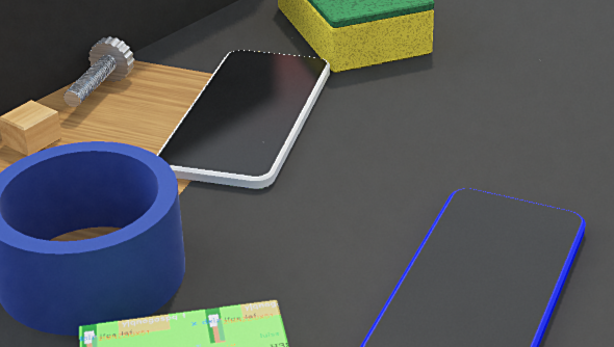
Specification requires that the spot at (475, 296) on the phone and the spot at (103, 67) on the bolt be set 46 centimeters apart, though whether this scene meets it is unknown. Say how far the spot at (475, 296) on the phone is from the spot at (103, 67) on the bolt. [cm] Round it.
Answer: roughly 30 centimeters
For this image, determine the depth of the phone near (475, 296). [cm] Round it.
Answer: It's about 52 centimeters away.
